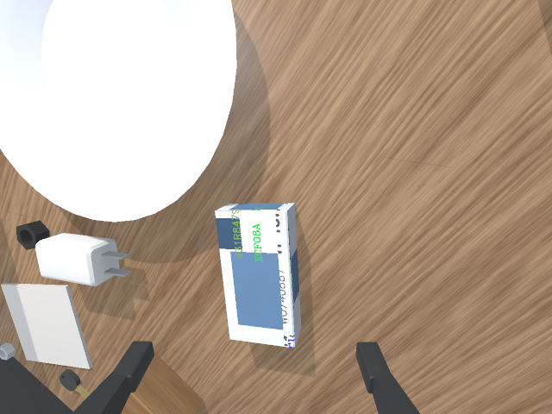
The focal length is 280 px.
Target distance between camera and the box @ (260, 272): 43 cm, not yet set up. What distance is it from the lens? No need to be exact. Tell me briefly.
15 cm, roughly.
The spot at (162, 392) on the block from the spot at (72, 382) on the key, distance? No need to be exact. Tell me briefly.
I'd say 11 cm.
